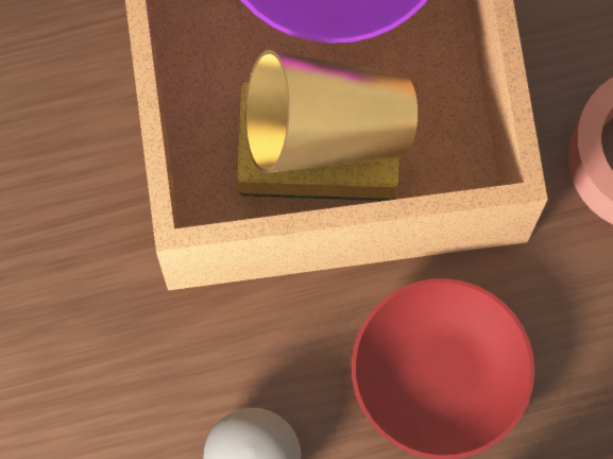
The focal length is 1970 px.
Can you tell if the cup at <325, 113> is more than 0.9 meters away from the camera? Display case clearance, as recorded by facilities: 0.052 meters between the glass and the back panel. yes
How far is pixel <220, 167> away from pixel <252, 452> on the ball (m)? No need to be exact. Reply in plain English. Between pixel <252, 452> on the ball and pixel <220, 167>, the distance is 0.2 meters.
